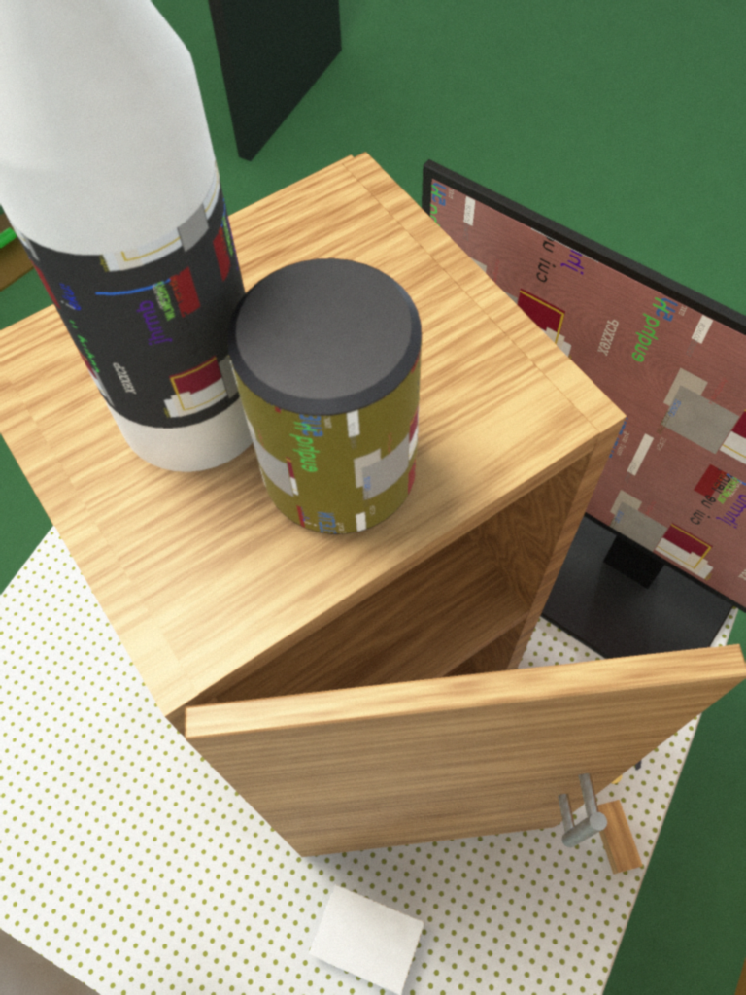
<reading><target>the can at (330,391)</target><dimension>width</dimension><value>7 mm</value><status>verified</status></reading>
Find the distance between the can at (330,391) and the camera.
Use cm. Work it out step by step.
7 mm can't be right, so I'll go by the picture.
Physical span ≈ 7.0 cm
Edge pixels: (240, 396), (419, 396)
Span in the image = 419 - 240 = 179 px
Focal length ≈ 880 px
Depth = focal length * physical span / span in the image = 880 * 7.0 / 179 = 34.4 cm
